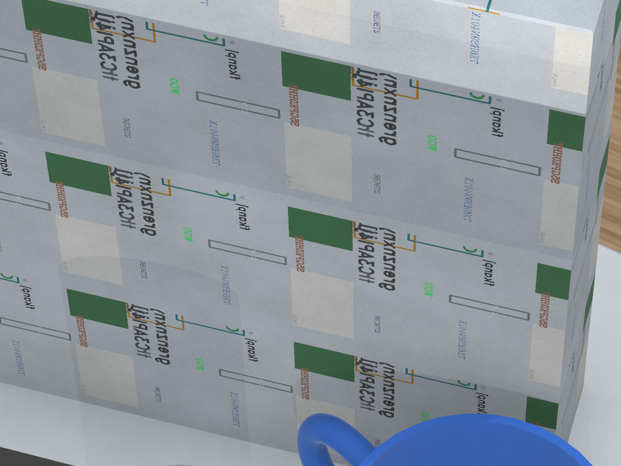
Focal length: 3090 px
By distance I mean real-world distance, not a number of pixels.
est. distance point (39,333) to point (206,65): 19 centimetres
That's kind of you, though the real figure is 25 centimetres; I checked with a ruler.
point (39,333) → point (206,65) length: 25 centimetres
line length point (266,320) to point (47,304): 11 centimetres
